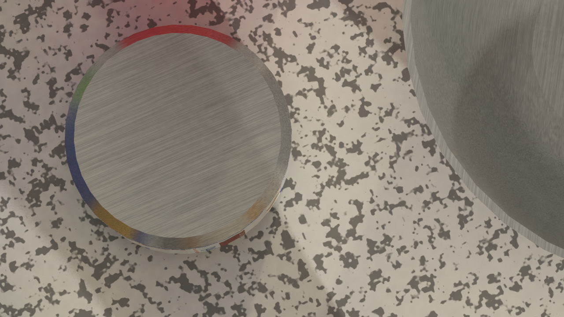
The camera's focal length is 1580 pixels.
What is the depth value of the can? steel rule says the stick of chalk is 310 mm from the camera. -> 585 mm.
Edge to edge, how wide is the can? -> 84 mm.
